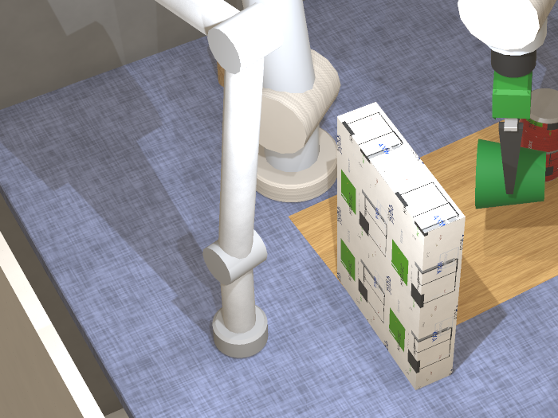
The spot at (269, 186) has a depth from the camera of 2.3 metres.
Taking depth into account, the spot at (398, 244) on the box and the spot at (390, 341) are 0.2 metres apart.
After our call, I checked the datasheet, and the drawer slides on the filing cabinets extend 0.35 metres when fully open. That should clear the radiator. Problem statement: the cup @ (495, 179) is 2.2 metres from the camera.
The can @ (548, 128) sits 2.3 metres from the camera.
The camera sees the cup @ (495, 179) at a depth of 2.2 metres.
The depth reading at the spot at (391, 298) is 2.1 metres.
